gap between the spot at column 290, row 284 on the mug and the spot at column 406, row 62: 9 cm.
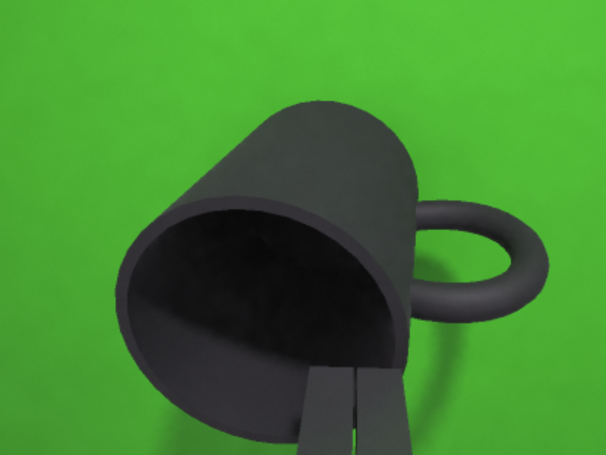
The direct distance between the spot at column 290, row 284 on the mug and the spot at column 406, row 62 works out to 9 cm.
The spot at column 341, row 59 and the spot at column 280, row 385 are 10.8 cm apart.
